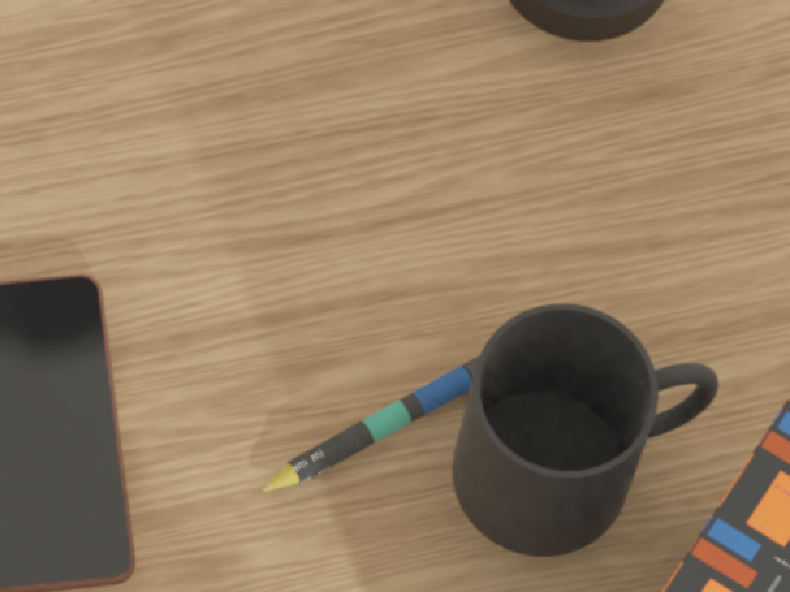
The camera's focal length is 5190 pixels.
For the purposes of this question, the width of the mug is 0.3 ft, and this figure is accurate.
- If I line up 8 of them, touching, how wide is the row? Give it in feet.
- That would be 2.4 ft.
